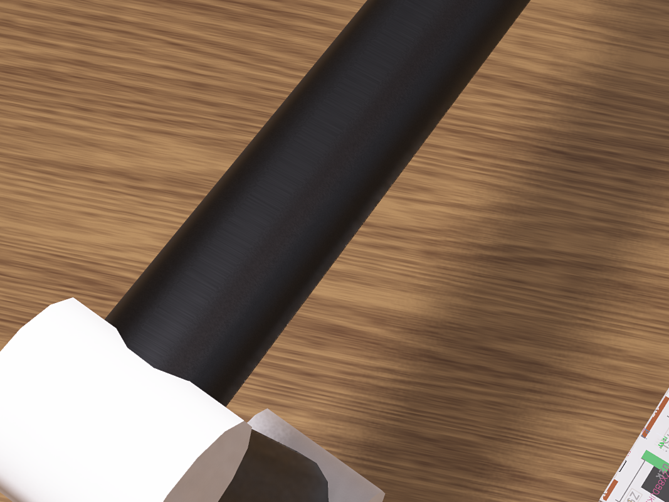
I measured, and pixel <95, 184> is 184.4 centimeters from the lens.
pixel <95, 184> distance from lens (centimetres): 184.4
